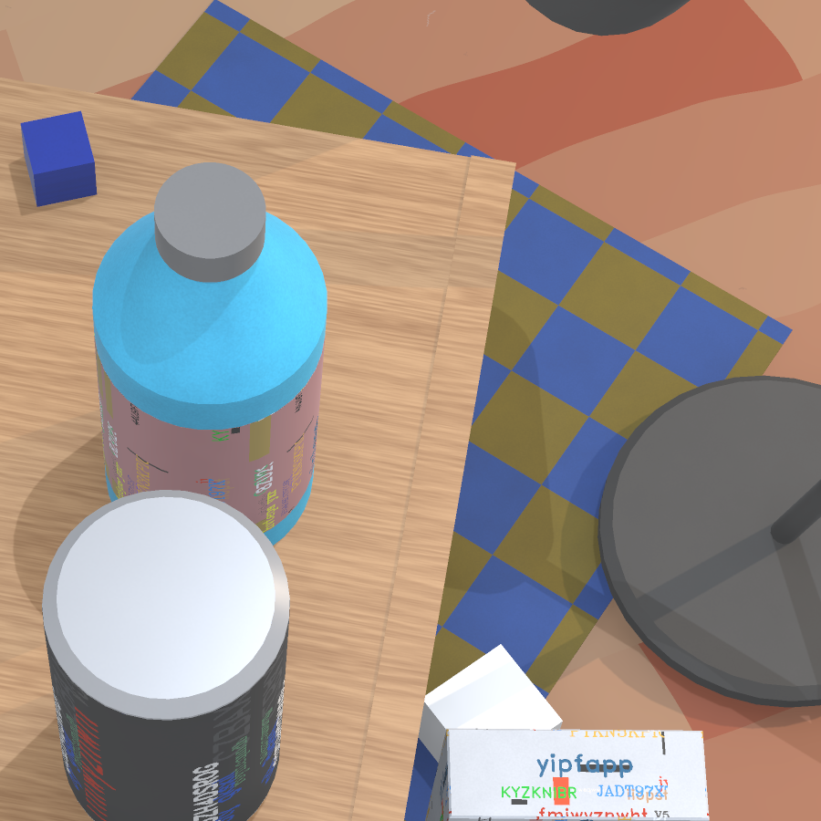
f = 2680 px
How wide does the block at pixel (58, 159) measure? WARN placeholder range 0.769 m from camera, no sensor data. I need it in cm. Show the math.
Depth ~ 88.8 cm
Opposite edges: (27, 165), (91, 152)
Size in the image = sqrt((91 - 27)**2 + (165 - 152)**2) = 65 px
Actual size = depth * size in the image / focal length = 88.8 * 65 / 2680 = 2.2 cm
